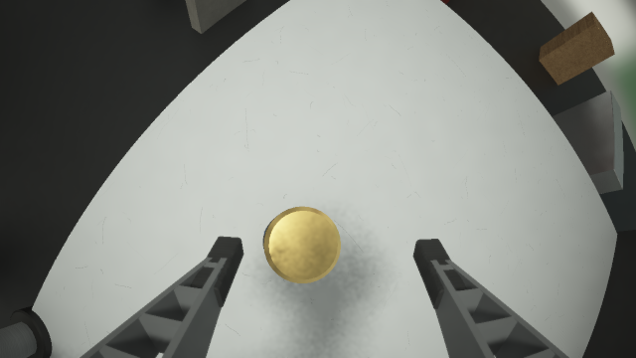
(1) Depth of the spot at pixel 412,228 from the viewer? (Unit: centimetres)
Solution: 38.4
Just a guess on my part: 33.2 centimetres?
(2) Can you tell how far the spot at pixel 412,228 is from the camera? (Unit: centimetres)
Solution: 38.4
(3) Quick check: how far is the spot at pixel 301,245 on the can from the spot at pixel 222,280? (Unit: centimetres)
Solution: 14.7
